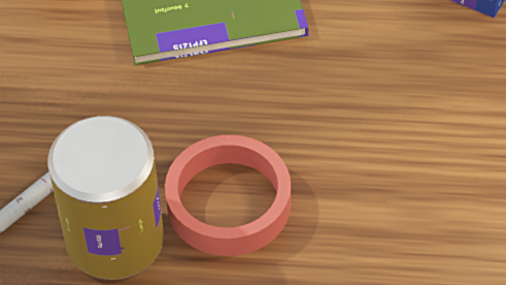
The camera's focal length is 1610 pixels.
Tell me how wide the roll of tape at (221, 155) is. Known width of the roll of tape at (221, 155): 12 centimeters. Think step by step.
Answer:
True size = 12.0 cm (your figure)
There's nothing to calculate: the width is 12.0 cm.
